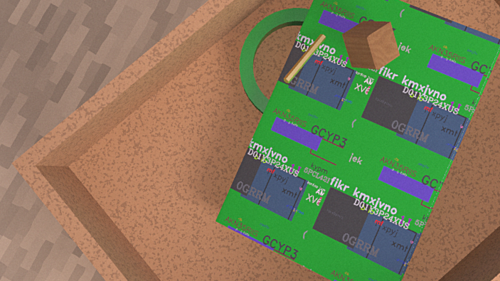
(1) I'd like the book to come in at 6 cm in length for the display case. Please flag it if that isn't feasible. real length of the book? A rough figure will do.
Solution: 22 cm
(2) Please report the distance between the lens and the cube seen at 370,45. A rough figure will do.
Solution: 69 cm
